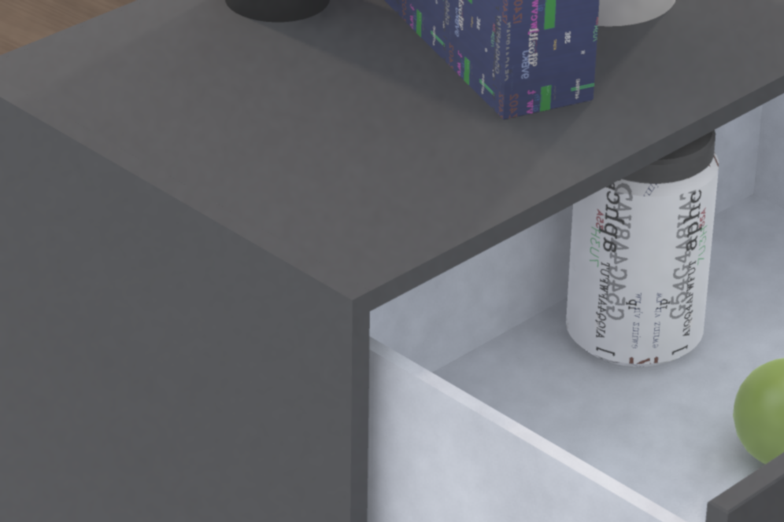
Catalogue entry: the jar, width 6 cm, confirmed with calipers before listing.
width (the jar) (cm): 6
